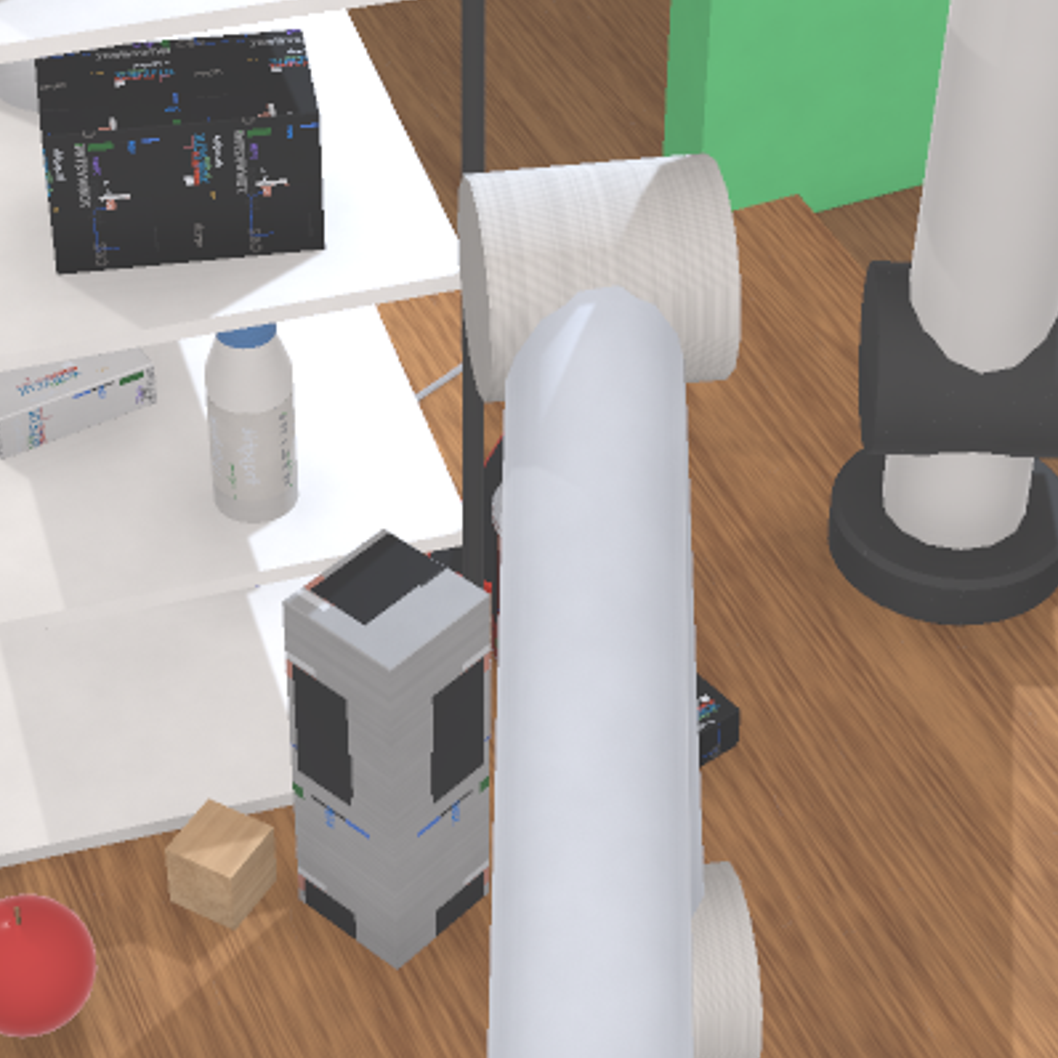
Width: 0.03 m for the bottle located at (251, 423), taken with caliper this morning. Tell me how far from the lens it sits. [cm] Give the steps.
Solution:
True size = 3.0 cm (your figure)
Edges: (208, 427), (293, 420)
Size in pixels = √((293 - 208)² + (427 - 420)²) = 85 px
Focal length ≈ 2990 px
Distance = focal length · true size / size in pixels = 2990 · 3.0 / 85 = 105.5 cm
